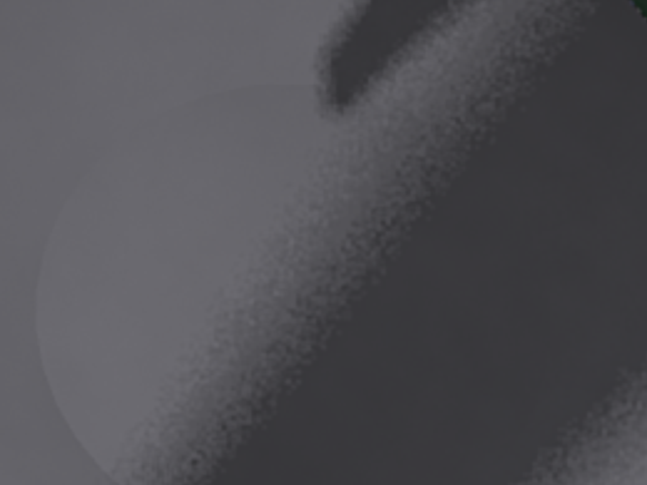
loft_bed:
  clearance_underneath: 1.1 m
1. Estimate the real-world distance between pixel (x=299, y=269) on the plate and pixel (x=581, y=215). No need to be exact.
0.08 m
